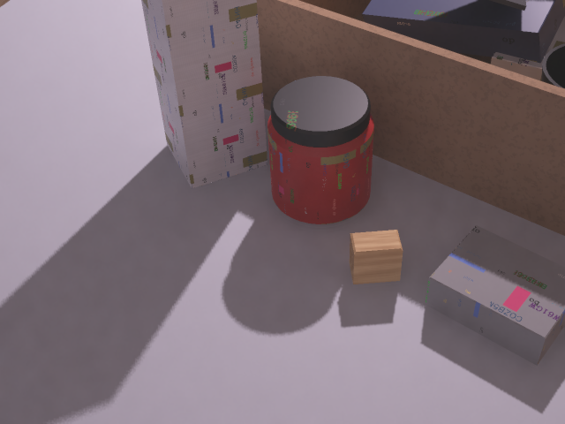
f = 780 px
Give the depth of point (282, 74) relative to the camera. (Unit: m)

0.7

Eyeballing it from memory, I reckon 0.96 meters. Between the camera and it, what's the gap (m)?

0.7

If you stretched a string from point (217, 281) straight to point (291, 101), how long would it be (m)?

0.147

